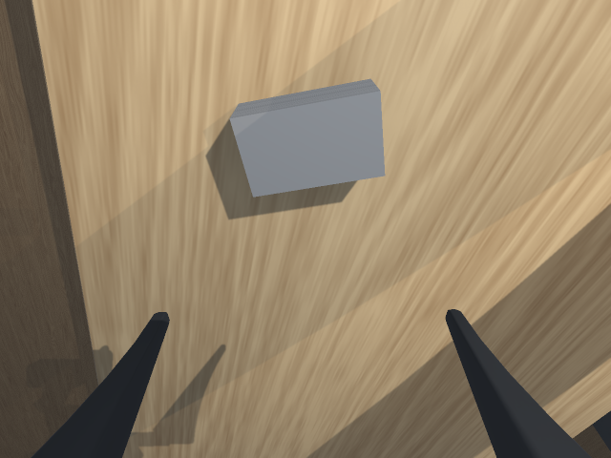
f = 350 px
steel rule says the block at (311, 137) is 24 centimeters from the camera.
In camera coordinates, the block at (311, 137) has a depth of 24 centimeters.
